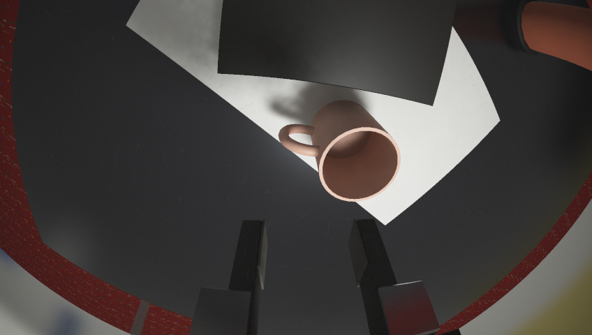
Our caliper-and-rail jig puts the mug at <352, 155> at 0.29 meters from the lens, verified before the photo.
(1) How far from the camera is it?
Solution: 0.29 meters
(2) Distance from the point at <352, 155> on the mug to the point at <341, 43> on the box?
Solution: 0.143 meters
